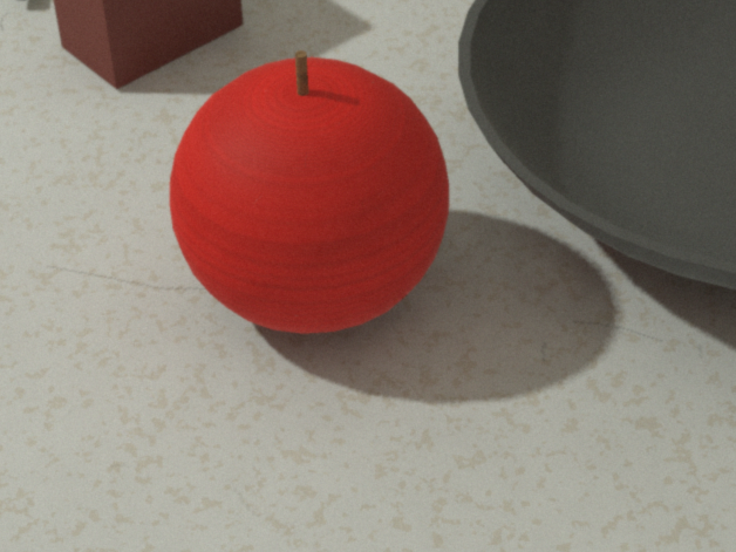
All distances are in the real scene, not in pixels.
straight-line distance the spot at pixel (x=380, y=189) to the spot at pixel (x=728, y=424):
9.2 cm
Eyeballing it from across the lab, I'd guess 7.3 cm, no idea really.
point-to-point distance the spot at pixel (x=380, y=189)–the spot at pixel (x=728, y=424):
9.2 cm
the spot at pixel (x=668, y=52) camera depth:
45.3 cm
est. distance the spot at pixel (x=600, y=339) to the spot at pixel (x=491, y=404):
3.3 cm
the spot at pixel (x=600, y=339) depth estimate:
38.3 cm
